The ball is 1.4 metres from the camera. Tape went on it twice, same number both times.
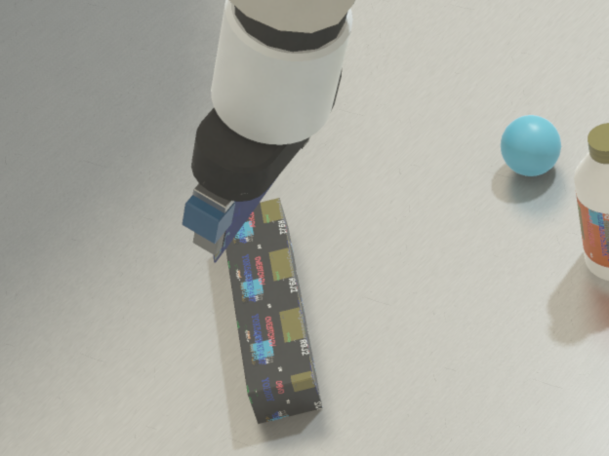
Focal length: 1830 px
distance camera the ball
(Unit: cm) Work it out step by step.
Distance from the camera ≈ 140.0 cm (your figure)
Answer: 140.0 cm
